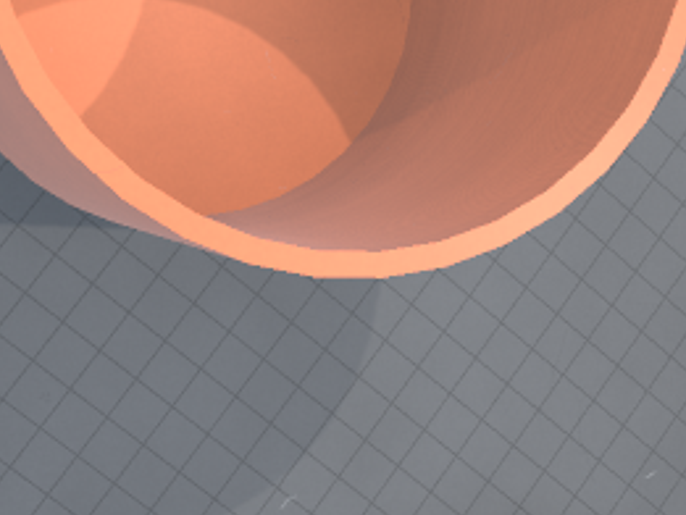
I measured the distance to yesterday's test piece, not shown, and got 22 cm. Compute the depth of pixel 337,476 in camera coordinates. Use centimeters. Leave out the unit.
24.1
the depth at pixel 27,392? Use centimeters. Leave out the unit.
21.9
